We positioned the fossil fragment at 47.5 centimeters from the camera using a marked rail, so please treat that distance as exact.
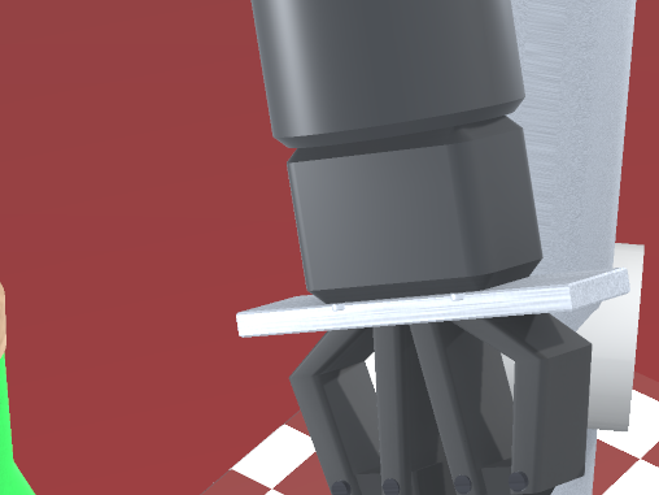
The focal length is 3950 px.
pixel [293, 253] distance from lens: 297.7 centimeters.
